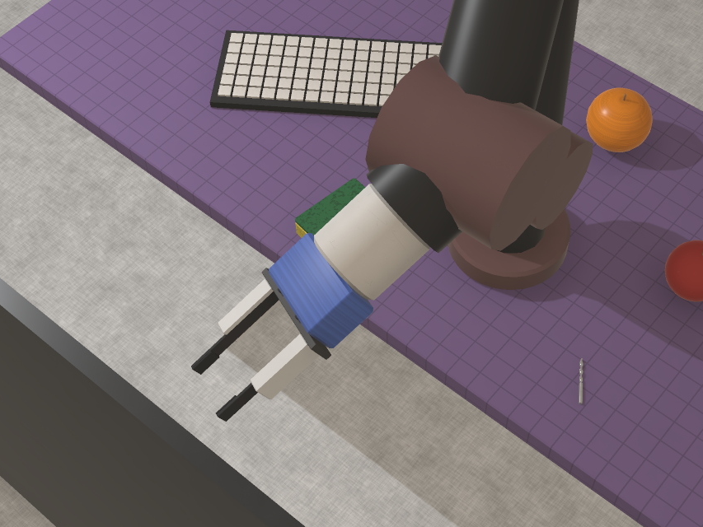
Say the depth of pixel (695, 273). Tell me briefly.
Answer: Approximately 1315 mm.
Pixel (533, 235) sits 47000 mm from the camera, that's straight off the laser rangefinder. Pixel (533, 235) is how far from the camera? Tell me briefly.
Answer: 47000 mm can't be right. It looks like about 1348 mm.
